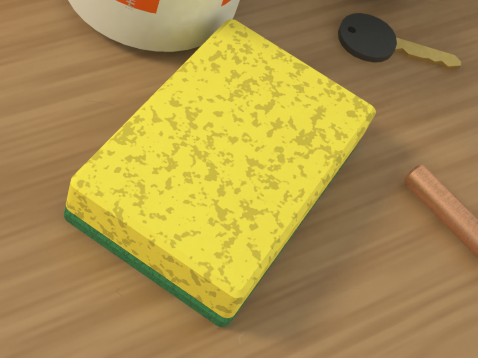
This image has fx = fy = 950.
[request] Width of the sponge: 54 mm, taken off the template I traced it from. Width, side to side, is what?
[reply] 54 mm.
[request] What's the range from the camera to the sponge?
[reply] 254 mm.
